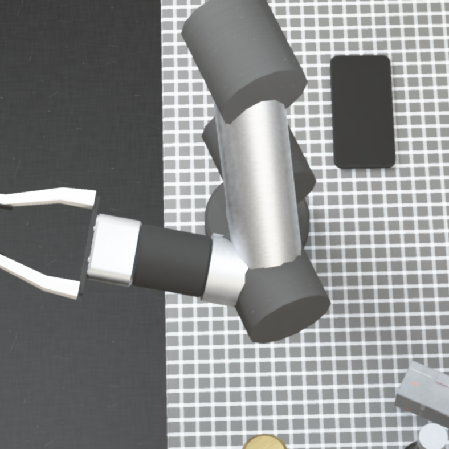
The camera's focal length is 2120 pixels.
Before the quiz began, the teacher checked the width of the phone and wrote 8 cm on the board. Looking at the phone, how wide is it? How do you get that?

True span ≈ 8.0 cm (as stated)
So the width is 8.0 cm.
